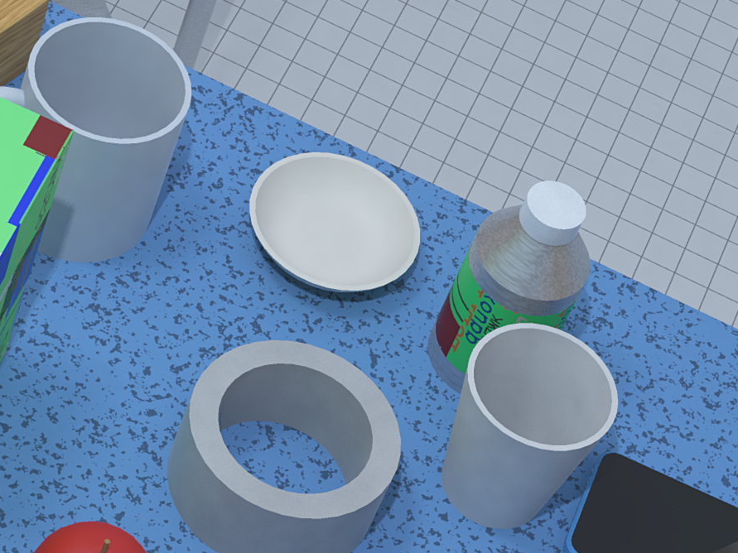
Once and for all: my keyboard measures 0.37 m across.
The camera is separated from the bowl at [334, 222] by 1.77 m.
